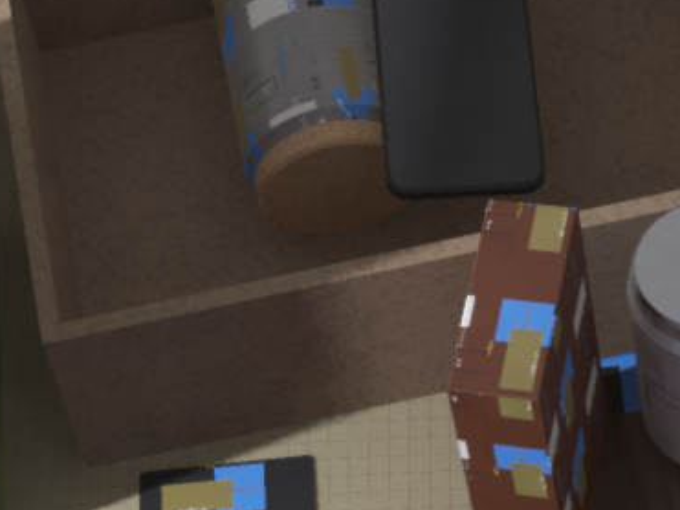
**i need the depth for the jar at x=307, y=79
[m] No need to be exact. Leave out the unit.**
2

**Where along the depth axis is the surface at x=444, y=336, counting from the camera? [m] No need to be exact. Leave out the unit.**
1.9

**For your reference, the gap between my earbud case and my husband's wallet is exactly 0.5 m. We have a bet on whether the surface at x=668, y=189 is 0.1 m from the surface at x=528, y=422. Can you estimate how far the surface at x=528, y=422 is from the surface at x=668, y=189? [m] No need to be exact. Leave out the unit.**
0.3

